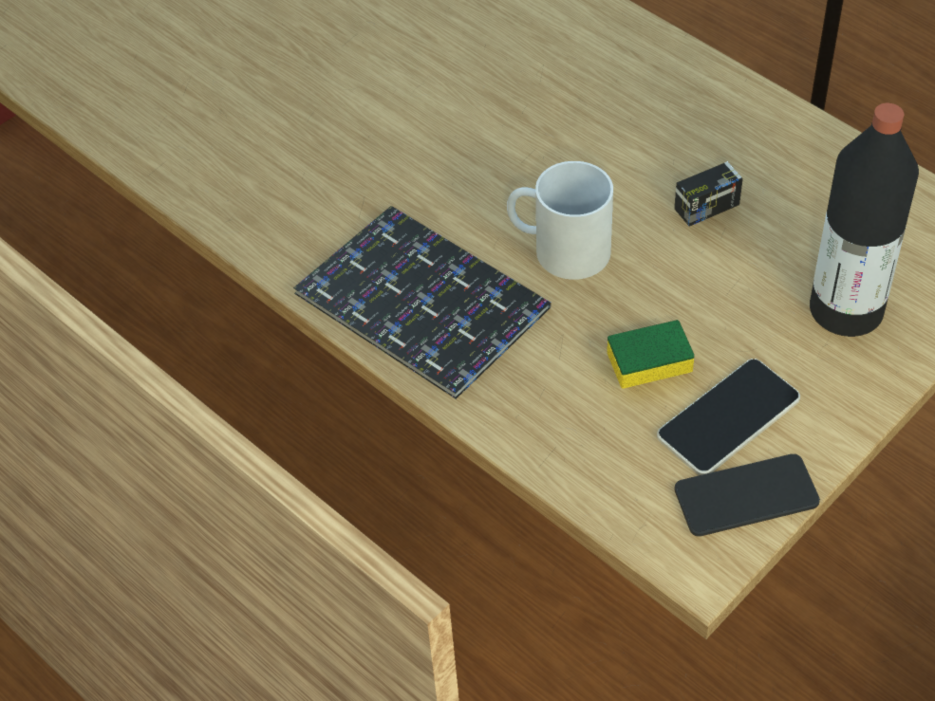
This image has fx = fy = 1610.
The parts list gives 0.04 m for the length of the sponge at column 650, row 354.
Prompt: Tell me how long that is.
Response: 0.04 m

